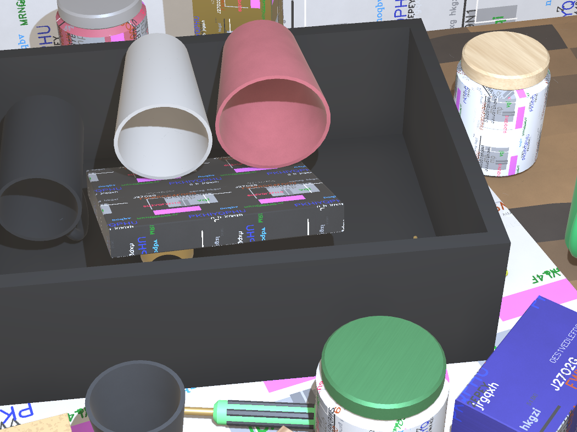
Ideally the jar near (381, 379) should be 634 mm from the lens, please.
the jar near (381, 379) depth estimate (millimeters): 730
